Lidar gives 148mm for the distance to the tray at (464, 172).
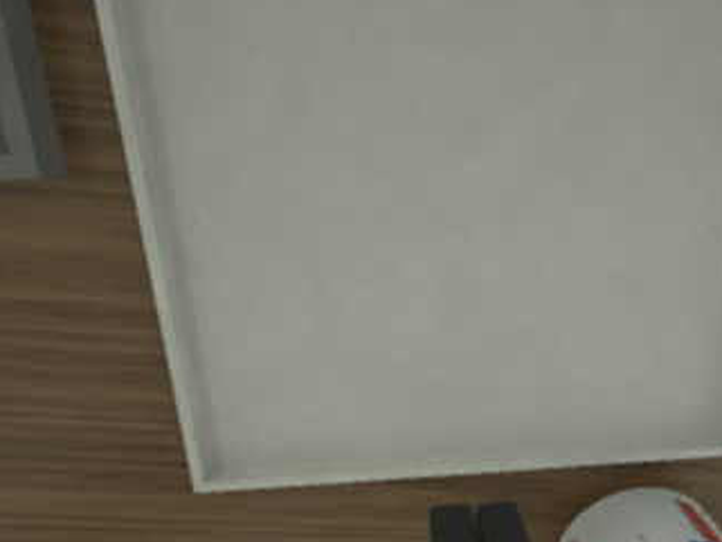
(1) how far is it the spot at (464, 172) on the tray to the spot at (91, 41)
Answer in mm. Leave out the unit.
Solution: 97
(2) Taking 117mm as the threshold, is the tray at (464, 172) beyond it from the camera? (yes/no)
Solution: yes
